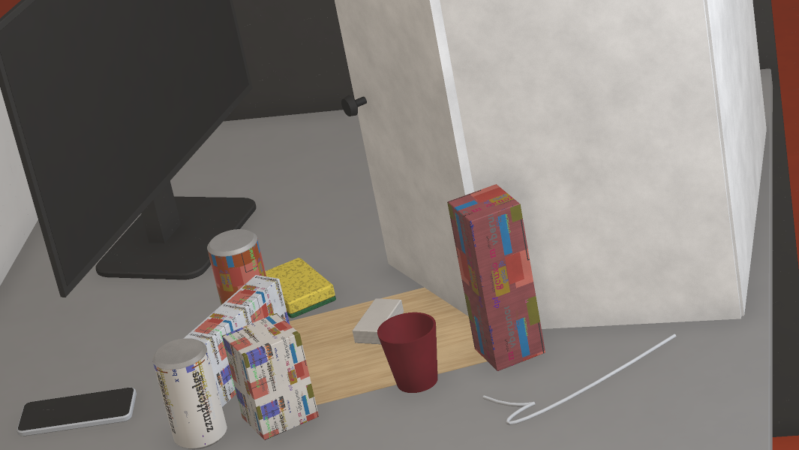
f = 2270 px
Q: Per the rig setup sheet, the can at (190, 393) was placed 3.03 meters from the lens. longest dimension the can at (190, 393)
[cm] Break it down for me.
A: Depth ~ 303.0 cm (given)
Endpoints: (175, 339), (203, 447)
Span in pixels = sqrt((203 - 175)**2 + (447 - 339)**2) = 112 px
Physical span = depth * span in pixels / focal length = 303.0 * 112 / 2270 = 14.9 cm
